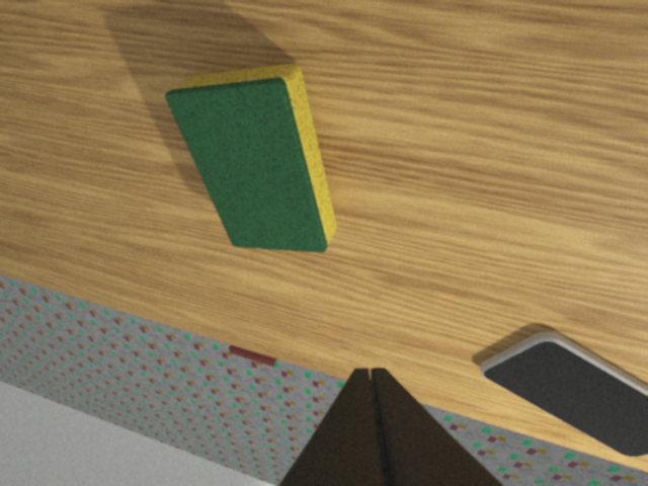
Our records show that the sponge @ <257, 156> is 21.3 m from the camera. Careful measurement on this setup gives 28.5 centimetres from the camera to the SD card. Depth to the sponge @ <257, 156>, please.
21.3 m can't be right. It looks like about 21.3 centimetres.
